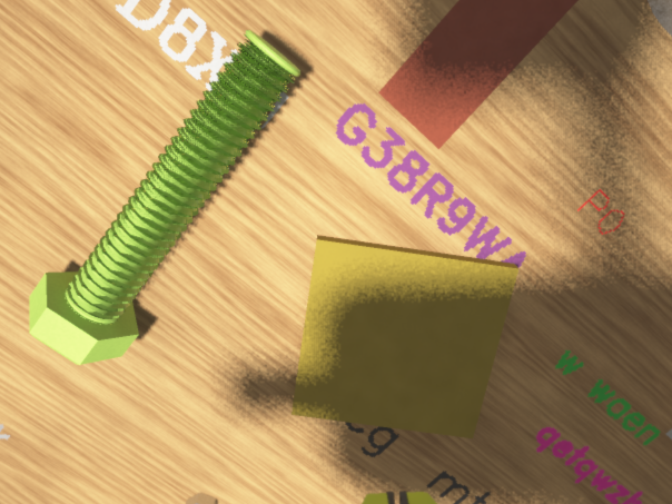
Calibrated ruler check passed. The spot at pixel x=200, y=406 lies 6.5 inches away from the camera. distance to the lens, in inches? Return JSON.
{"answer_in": 6.5}

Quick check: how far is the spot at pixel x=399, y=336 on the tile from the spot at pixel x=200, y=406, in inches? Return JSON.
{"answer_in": 2.4}

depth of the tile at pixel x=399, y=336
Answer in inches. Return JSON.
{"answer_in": 6}

